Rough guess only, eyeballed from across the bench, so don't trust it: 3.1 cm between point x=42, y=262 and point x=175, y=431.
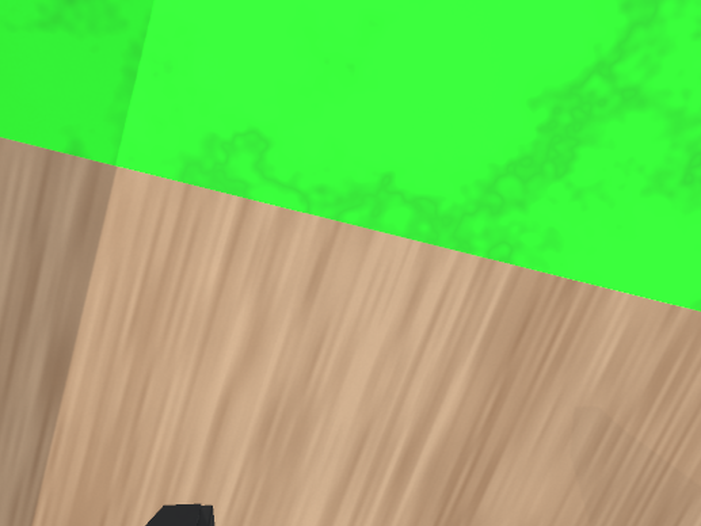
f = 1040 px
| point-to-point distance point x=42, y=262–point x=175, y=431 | 6.1 cm |
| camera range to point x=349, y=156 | 26.2 cm |
